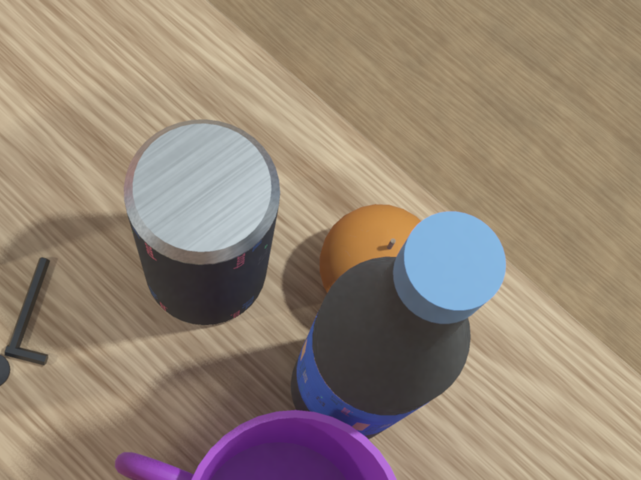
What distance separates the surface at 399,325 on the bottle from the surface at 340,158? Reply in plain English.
Straight line: 24.3 centimetres.
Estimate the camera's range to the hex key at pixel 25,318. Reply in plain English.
Around 46.3 centimetres.
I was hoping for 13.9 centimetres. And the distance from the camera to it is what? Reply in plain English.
46.3 centimetres or so.
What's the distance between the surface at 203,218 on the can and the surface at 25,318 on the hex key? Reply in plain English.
Roughly 15.1 centimetres in a straight line.
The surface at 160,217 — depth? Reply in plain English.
I'd say 36.6 centimetres.
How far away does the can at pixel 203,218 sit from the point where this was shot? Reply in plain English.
The camera is 36.8 centimetres from the can at pixel 203,218.
